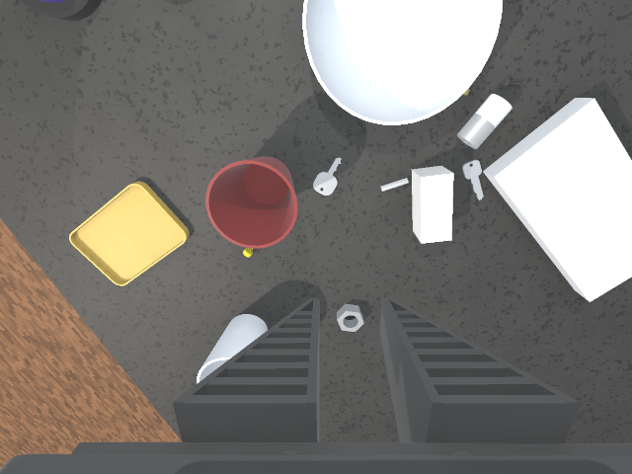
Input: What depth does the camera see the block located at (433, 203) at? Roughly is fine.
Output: ~36cm
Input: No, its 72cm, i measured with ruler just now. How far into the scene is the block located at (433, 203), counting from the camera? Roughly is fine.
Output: 72cm
